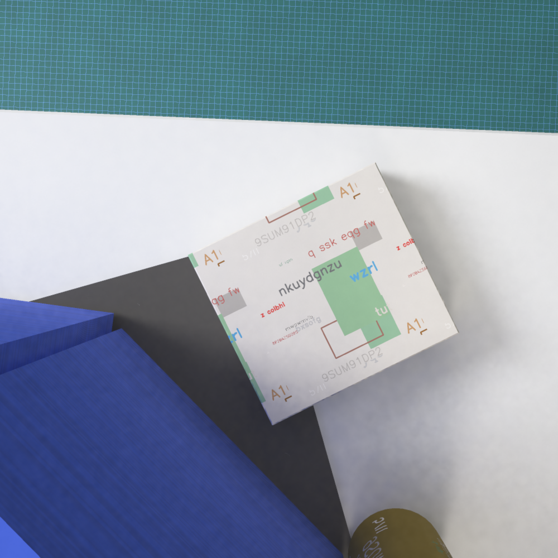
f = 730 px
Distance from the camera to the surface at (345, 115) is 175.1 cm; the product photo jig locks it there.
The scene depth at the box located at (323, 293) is 58.3 cm.
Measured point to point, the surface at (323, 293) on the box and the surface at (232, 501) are 17.9 cm apart.
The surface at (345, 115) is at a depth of 175.1 cm.
